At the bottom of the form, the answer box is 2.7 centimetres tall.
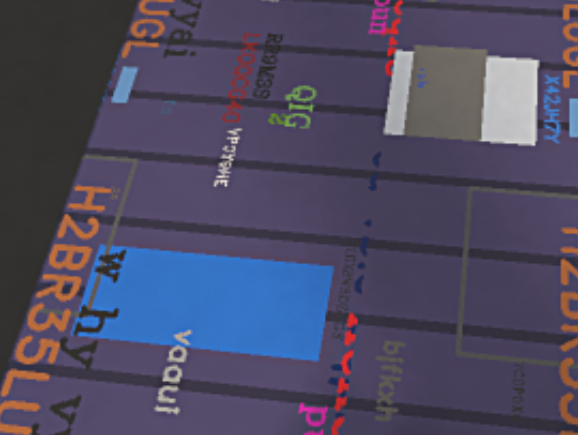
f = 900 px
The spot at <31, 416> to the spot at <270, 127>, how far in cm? Approx. 13.1 centimetres
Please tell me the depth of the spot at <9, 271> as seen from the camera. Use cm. Approx. 120.7 centimetres
